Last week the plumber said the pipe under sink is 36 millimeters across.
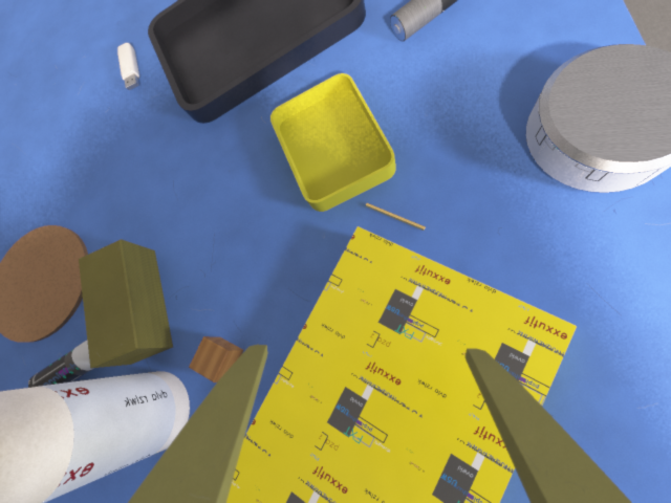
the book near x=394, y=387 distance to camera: 197 millimeters.
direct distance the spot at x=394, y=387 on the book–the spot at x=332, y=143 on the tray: 182 millimeters.
